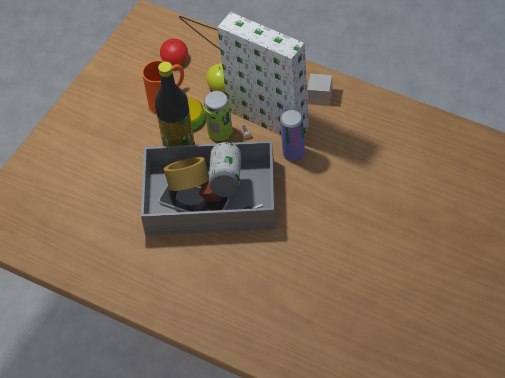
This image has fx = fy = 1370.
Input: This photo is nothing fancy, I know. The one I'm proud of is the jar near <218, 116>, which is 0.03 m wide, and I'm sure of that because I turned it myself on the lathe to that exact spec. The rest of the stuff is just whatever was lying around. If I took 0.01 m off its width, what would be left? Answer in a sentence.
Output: It works out to 0.02 m.
